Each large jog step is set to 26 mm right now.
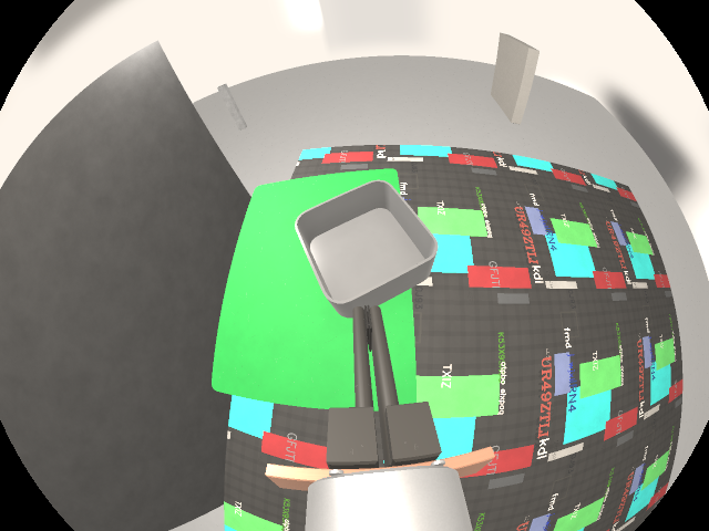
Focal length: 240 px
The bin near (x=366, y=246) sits 453 mm from the camera.
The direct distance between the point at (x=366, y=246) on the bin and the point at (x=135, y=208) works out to 539 mm.
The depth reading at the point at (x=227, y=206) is 734 mm.
